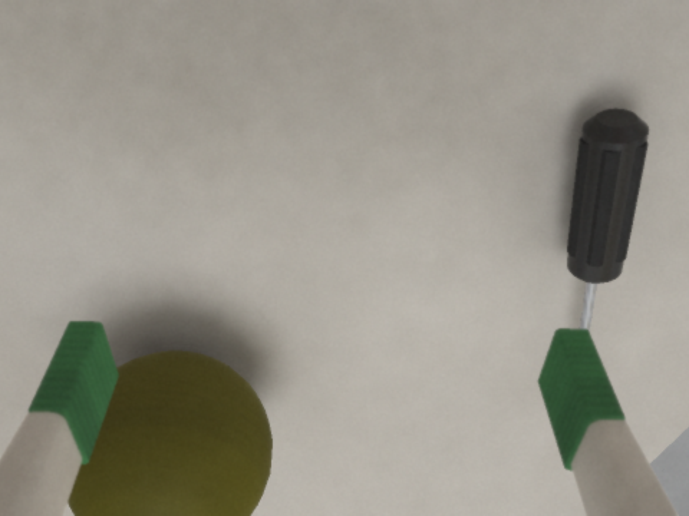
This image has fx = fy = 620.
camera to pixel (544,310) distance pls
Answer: Roughly 21.3 centimetres
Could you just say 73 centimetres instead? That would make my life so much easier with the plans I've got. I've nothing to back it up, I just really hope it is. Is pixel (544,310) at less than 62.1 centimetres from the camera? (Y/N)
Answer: Y
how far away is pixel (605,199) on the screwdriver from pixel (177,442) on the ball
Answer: Roughly 13.5 centimetres
